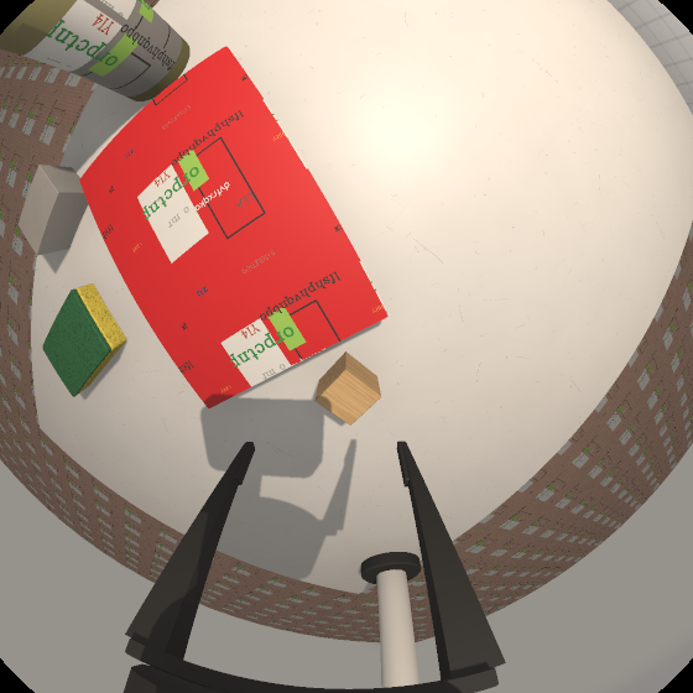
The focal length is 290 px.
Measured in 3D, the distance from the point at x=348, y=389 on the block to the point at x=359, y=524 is 21.5 centimetres.
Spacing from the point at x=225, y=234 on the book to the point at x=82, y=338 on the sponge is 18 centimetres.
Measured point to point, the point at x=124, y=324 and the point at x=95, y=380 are 9.9 centimetres apart.
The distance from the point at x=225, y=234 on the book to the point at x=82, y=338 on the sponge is 18 centimetres.
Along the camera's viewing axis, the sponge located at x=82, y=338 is 19.2 centimetres out.
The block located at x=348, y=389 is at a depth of 20.3 centimetres.
